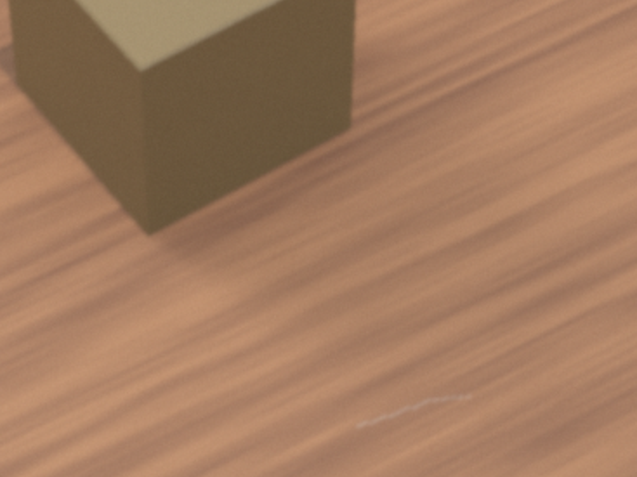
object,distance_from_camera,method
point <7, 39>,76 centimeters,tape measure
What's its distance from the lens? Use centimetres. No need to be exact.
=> Depth: 76 centimeters.
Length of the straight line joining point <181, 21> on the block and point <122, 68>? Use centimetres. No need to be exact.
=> I get 2 centimeters.
